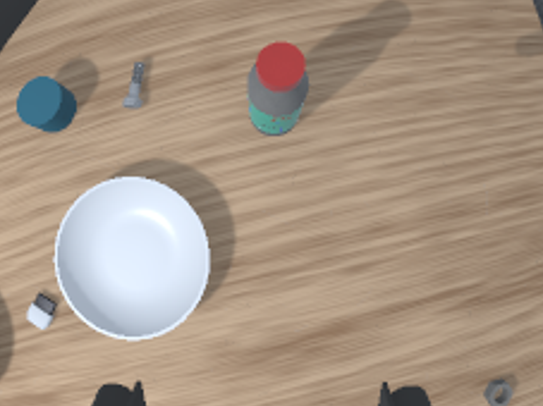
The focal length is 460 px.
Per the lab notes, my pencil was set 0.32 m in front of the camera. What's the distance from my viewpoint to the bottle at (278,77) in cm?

27.6

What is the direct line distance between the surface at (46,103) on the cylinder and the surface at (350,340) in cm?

34.5

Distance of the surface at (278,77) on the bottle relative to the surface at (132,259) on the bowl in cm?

21.5

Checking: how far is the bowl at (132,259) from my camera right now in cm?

39.6

